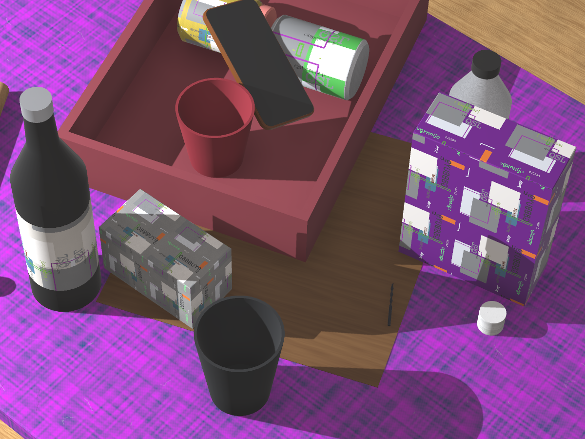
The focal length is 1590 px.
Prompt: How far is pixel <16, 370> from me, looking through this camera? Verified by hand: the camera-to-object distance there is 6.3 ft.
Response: 6.3 ft

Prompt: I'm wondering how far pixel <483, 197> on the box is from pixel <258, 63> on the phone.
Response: 1.3 ft

